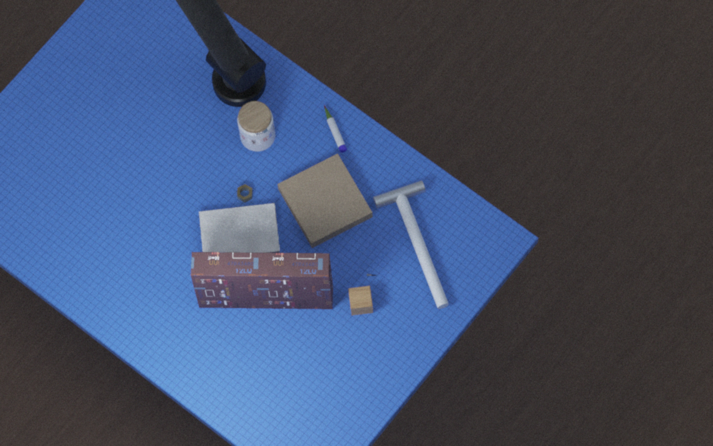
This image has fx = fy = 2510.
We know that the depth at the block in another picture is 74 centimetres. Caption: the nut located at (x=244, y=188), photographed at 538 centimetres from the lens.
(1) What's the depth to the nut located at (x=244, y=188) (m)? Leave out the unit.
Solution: 5.38
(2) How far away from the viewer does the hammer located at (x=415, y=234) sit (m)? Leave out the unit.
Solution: 5.31
